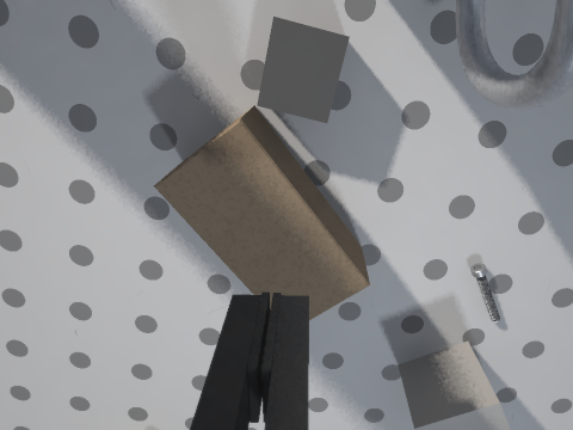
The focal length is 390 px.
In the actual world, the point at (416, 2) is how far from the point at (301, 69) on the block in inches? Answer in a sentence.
The direct distance between the point at (301, 69) on the block and the point at (416, 2) works out to 2.2 inches.
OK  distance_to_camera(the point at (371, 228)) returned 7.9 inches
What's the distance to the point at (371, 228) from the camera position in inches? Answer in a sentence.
Relative to the camera, the point at (371, 228) sits at a depth of 7.9 inches.
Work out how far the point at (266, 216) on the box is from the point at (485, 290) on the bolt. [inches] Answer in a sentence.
As the crow flies, the point at (266, 216) on the box to the point at (485, 290) on the bolt is 5 inches.
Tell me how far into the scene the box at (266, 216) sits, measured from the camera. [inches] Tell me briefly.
The box at (266, 216) sits 6.3 inches from the camera.
